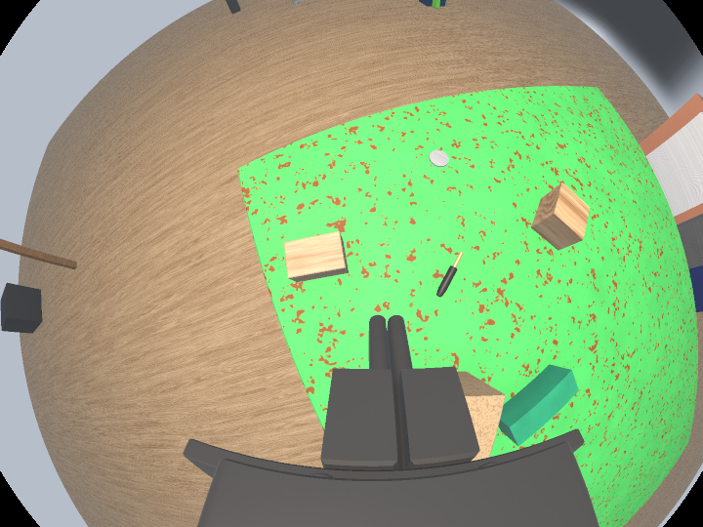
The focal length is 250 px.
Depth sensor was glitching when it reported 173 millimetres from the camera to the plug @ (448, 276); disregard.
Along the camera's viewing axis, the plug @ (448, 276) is 222 millimetres out.
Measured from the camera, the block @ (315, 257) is 214 millimetres away.
